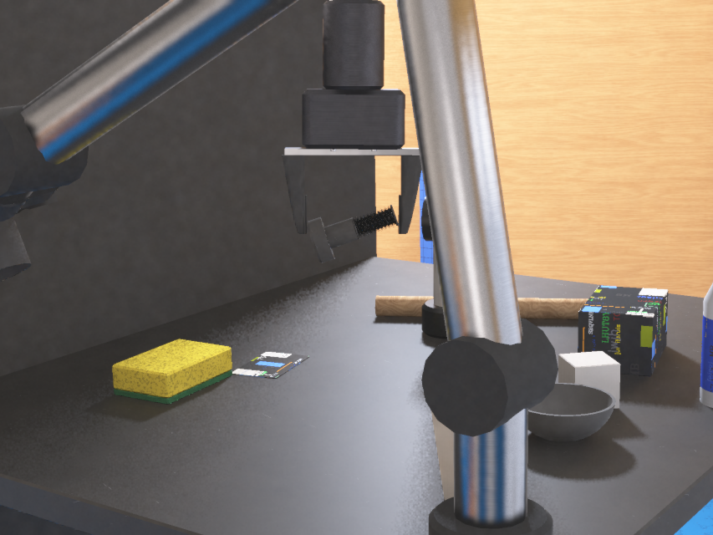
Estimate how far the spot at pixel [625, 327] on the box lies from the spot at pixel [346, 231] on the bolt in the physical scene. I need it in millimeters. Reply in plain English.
Taking depth into account, the spot at pixel [346, 231] on the bolt and the spot at pixel [625, 327] on the box are 376 millimeters apart.
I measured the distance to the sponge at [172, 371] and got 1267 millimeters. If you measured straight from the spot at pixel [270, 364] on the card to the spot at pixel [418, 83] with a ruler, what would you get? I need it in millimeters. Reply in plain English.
The direct distance between the spot at pixel [270, 364] on the card and the spot at pixel [418, 83] works out to 603 millimeters.
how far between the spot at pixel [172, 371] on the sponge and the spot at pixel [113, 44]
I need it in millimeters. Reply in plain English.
Going straight from the spot at pixel [172, 371] on the sponge to the spot at pixel [113, 44] covers 431 millimeters.
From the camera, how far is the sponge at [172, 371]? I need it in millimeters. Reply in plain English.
Along the camera's viewing axis, the sponge at [172, 371] is 1267 millimeters out.
